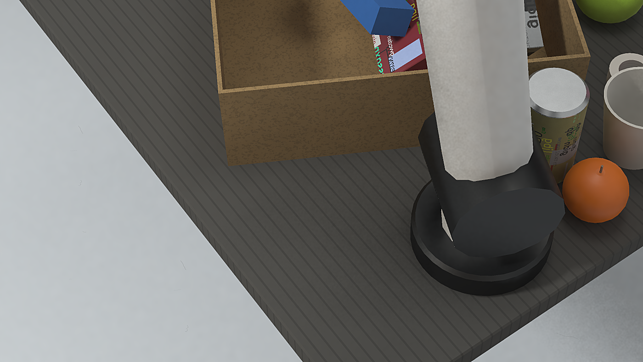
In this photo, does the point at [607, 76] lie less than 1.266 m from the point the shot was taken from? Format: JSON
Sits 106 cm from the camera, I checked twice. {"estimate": true}
